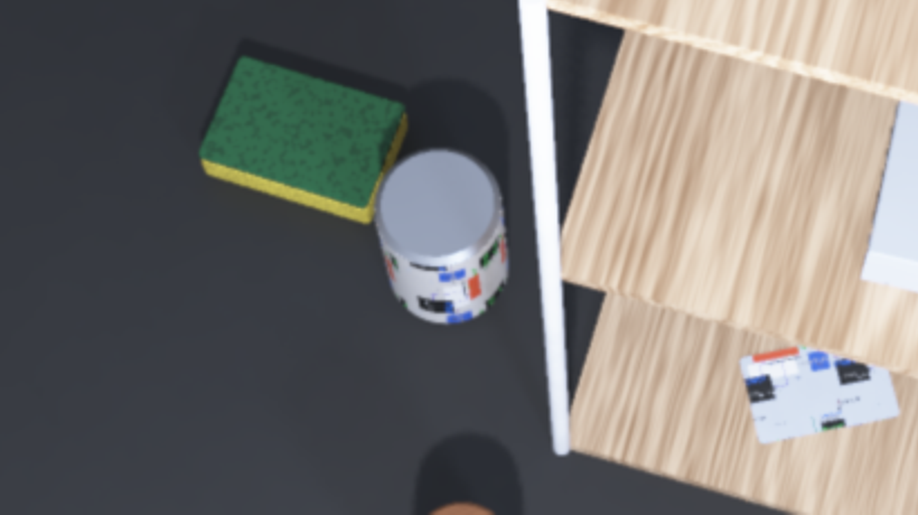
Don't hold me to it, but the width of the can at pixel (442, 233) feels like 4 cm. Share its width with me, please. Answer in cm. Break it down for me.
Depth: about 138.6 cm
Opposite edges: (380, 242), (502, 227)
Size in the image = sqrt((502 - 380)^2 + (242 - 227)^2) = 123 px
Focal length: about 2400 px
True size = depth * size in the image / focal length = 138.6 * 123 / 2400 = 7.1 cm
